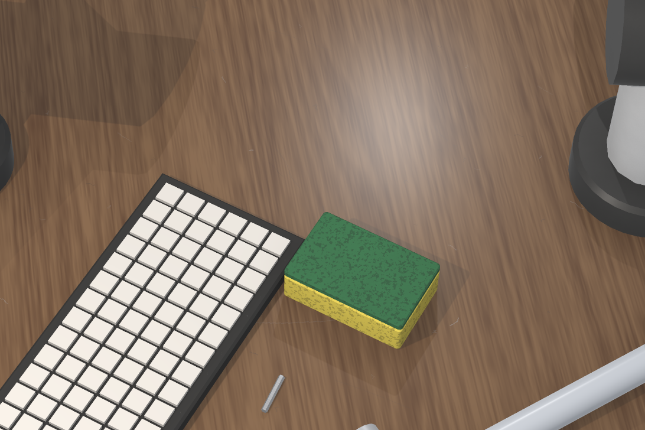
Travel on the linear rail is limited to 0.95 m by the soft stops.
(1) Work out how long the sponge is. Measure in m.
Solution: roughly 0.1 m
